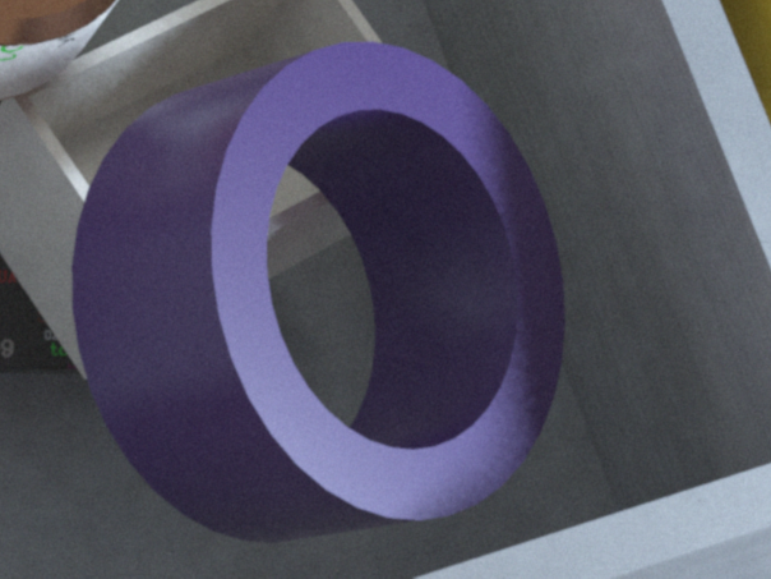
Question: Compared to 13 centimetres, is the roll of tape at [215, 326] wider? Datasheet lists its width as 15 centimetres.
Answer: yes

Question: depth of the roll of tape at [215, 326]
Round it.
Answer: 93 centimetres

